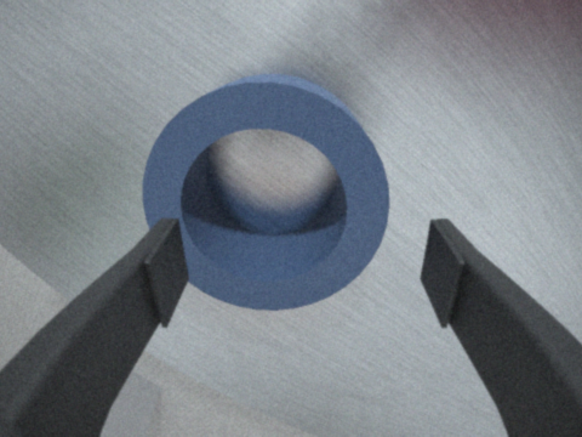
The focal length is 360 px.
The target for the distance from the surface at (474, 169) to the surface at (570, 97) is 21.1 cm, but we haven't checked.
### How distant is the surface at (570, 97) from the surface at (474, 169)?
8.4 cm

